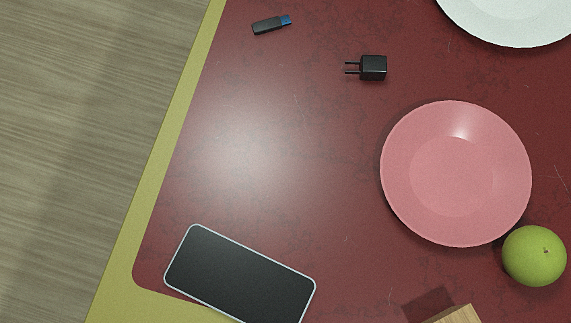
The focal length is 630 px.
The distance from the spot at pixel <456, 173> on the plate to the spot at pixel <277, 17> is 0.283 m.
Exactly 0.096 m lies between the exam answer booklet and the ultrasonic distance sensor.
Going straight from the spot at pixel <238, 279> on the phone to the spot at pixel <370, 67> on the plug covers 0.285 m.
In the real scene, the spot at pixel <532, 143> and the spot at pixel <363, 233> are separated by 0.228 m, point to point.
